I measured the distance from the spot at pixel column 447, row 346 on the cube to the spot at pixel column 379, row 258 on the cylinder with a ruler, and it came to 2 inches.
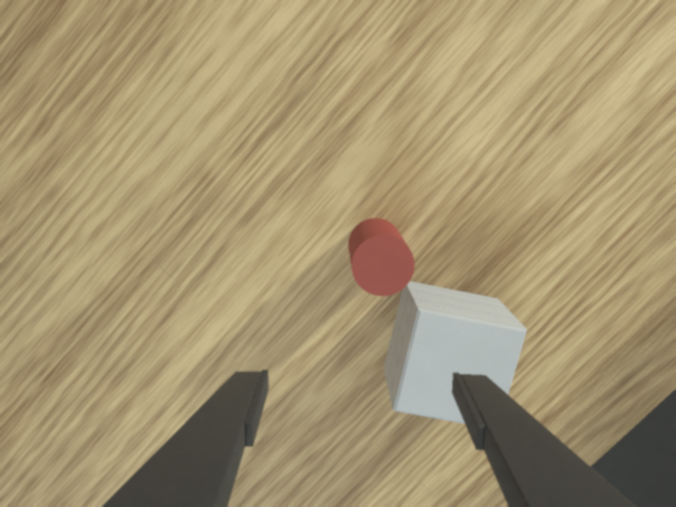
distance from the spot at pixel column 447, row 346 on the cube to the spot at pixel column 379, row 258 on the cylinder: 2 inches.
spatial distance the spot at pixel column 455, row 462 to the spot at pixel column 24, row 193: 10.7 inches.
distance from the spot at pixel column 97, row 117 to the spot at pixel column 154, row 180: 1.6 inches.
